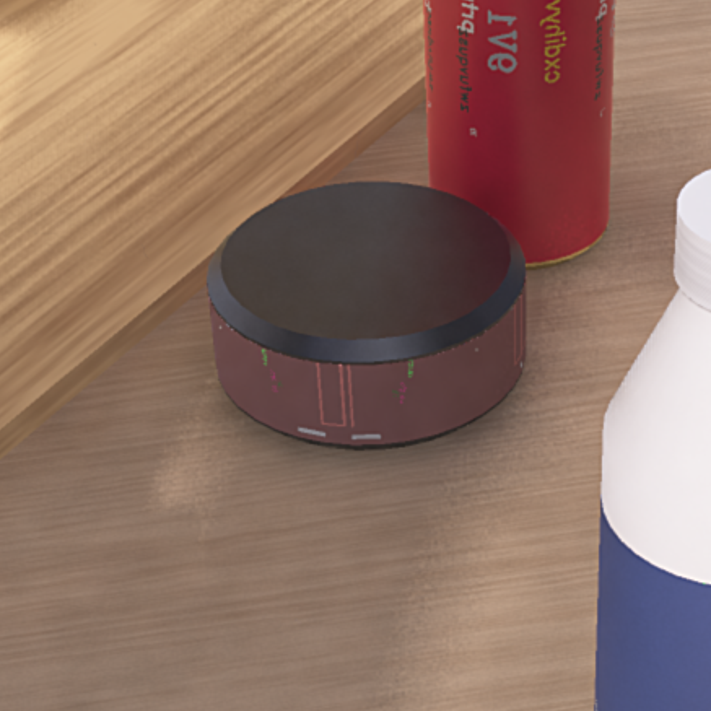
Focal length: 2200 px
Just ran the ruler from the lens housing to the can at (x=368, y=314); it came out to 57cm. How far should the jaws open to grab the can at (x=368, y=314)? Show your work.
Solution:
Distance = 57.0 cm (your figure)
Edges: (210, 315), (524, 315)
Size in the image = 524 - 210 = 314 px
Physical size = distance * size in the image / focal length = 57.0 * 314 / 2200 = 8.1 cm
